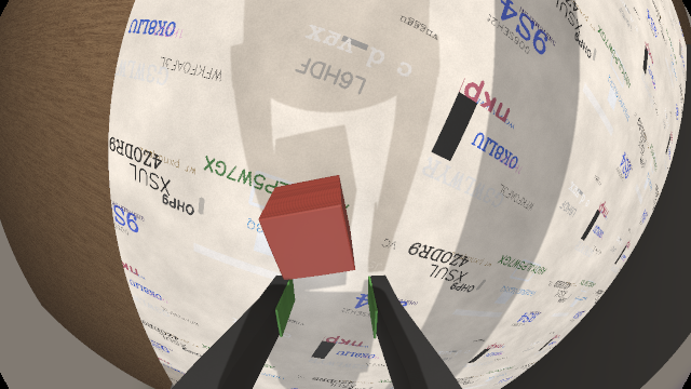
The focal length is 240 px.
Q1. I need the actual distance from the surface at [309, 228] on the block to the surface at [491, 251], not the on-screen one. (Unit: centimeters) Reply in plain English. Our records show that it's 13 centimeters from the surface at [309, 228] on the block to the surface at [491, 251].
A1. Straight-line distance, the surface at [309, 228] on the block to the surface at [491, 251]: 13 centimeters.

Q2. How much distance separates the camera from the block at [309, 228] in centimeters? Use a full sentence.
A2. The block at [309, 228] sits 9 centimeters from the camera.

